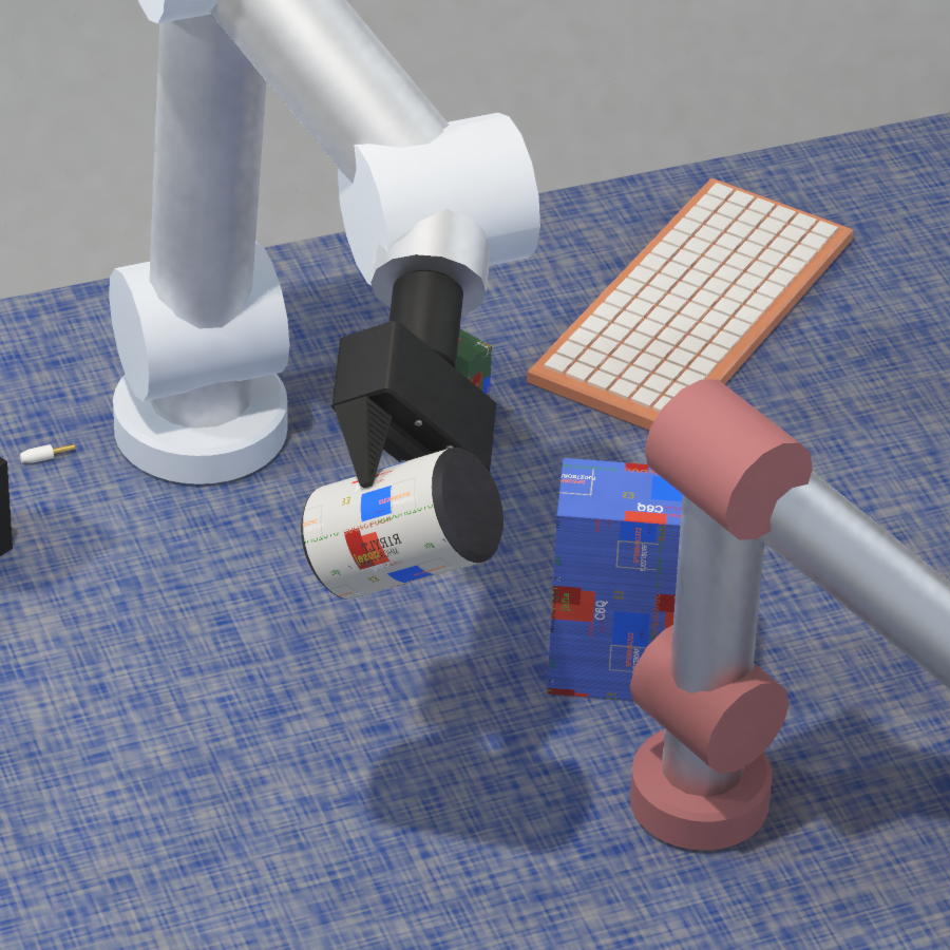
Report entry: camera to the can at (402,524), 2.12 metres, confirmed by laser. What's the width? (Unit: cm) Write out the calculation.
Depth = 212.0 cm (from the question)
Edges: (386, 467), (418, 580)
Size in pixels = √((418 − 386)² + (580 − 467)²) = 117 px
Focal length ≈ 3950 px
Actual size = depth × size in pixels / focal length = 212.0 × 117 / 3950 = 6.3 cm
